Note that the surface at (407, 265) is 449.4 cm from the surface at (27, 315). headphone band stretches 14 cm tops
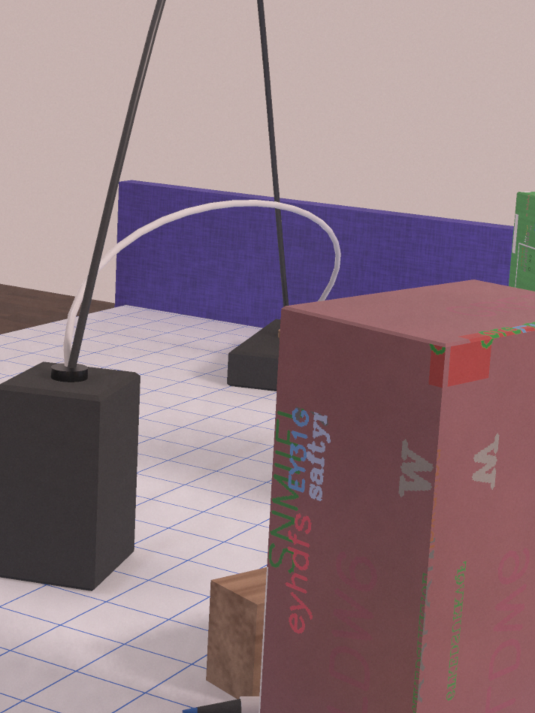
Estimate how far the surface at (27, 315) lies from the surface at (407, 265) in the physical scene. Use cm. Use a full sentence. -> The surface at (407, 265) and the surface at (27, 315) are 449.4 cm apart.
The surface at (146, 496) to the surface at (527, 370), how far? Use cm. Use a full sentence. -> A string stretched from the surface at (146, 496) to the surface at (527, 370) would measure 41.1 cm.
